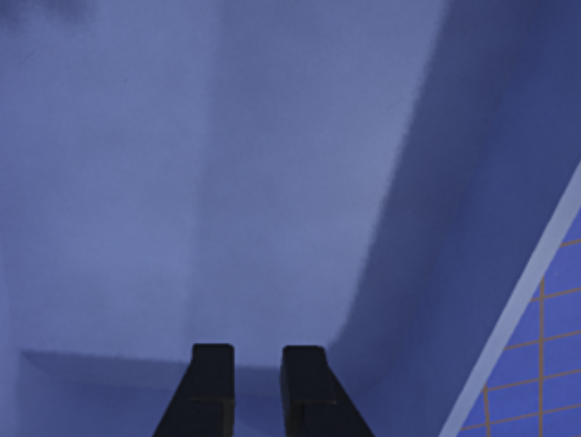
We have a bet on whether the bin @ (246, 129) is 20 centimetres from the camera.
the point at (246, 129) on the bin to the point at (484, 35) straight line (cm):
9.8
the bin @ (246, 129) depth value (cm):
21.4
